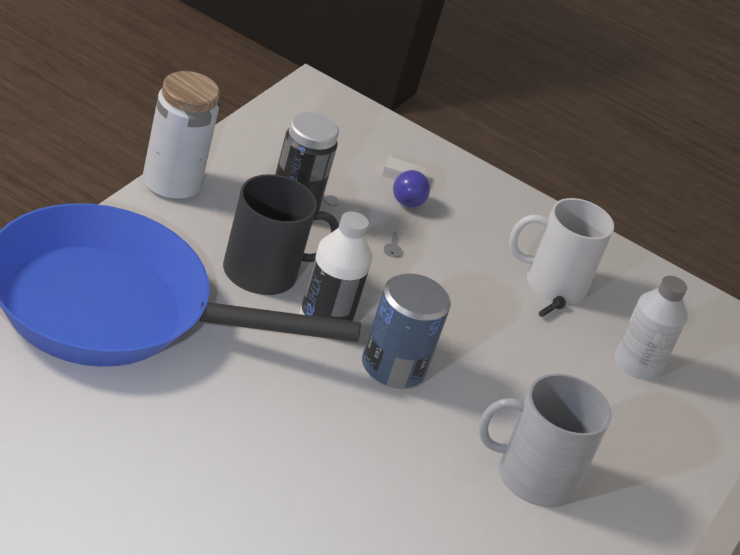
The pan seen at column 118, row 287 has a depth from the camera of 1.86 m.
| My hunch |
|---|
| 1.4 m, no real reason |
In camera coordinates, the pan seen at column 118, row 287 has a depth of 1.86 m.
